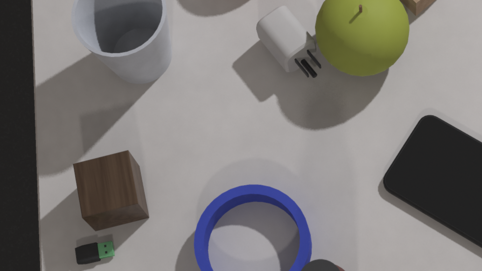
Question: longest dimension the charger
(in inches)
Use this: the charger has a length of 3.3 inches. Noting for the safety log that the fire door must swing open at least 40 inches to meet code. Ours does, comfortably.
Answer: 3.3 inches end to end.

